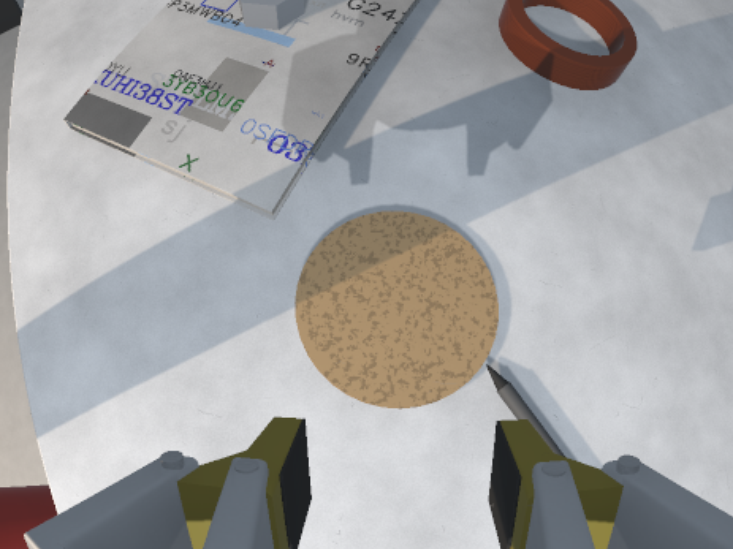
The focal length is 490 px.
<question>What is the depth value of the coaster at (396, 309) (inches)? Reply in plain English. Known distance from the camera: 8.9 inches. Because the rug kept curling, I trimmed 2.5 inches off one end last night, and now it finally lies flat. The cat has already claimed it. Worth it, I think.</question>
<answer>8.9 inches from the camera.</answer>
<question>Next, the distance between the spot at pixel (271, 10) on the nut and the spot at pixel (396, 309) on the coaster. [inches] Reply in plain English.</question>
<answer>Straight line: 7.4 inches.</answer>
